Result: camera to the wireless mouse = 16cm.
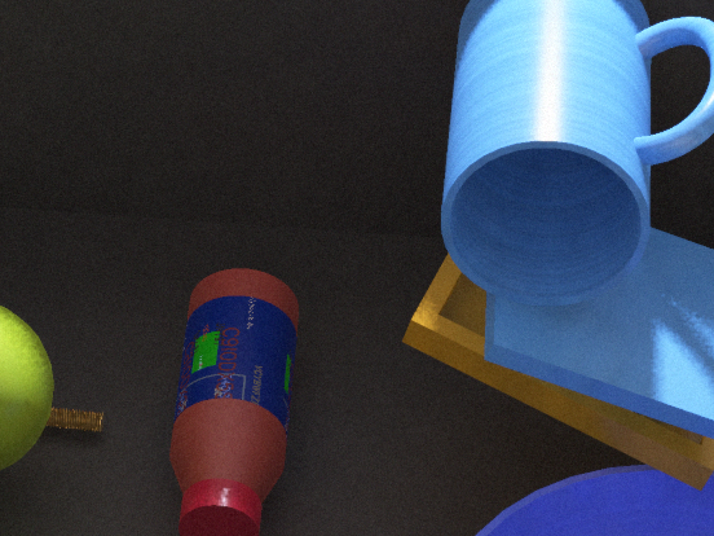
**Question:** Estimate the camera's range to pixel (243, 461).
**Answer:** 107.3cm.

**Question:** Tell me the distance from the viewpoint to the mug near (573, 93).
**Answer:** 100.1cm.

